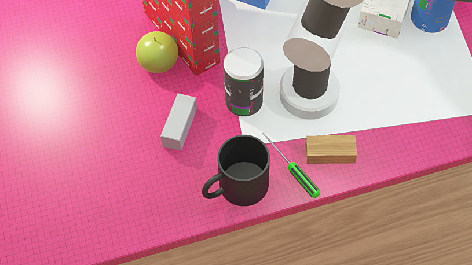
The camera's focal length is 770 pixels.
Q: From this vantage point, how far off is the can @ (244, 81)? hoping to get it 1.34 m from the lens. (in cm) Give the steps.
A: Physical size ≈ 6.3 cm
Endpoints: (224, 82), (263, 82)
Size in the image = 263 - 224 = 39 px
Distance = focal length × physical size / size in the image = 770 × 6.3 / 39 = 124.4 cm
